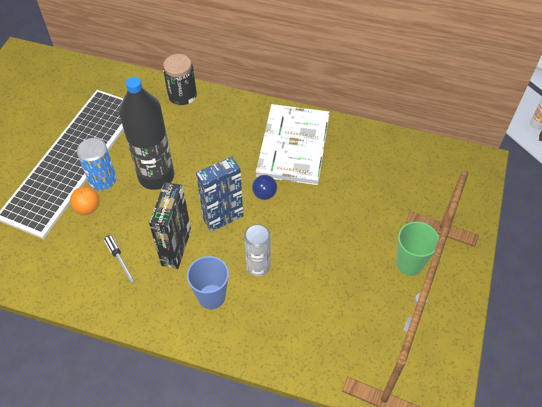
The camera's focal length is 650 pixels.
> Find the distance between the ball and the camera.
About 1.47 m
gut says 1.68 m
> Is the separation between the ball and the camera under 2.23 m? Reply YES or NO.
YES
